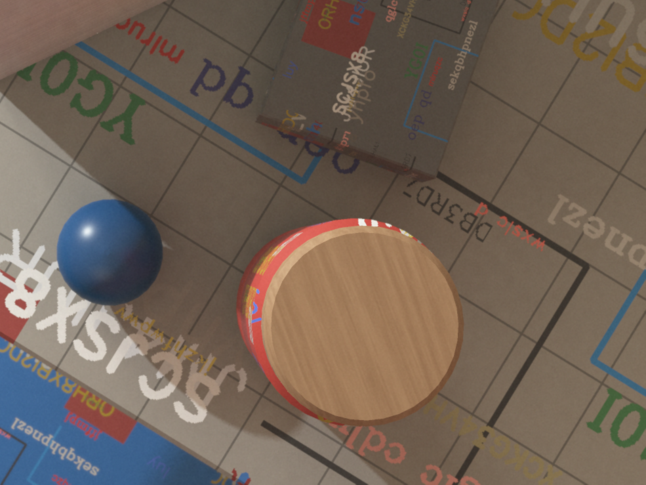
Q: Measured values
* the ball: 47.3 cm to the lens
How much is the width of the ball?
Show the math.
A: Distance = 47.3 cm, as given
Endpoints: (56, 252), (162, 252)
Span in pixels = 162 - 56 = 106 px
Focal length: about 1290 px
Real span = distance * span in pixels / focal length = 47.3 * 106 / 1290 = 3.9 cm
